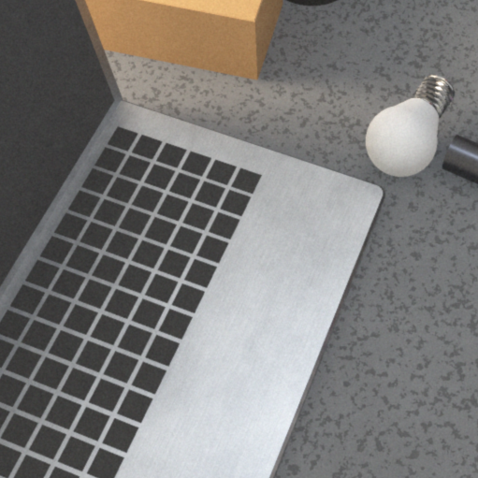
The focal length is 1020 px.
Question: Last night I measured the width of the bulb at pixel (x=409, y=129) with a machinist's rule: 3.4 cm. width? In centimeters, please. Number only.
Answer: 3.4

